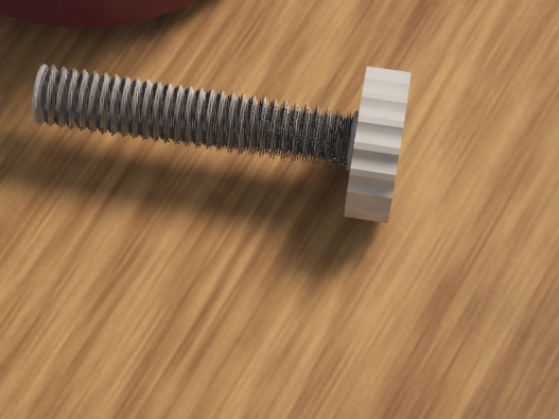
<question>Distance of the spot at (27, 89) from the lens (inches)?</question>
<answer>~14.4 inches</answer>
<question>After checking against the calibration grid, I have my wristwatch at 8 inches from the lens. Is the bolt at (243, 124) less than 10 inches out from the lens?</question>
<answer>No</answer>
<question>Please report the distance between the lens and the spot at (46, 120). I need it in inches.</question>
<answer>~13.7 inches</answer>
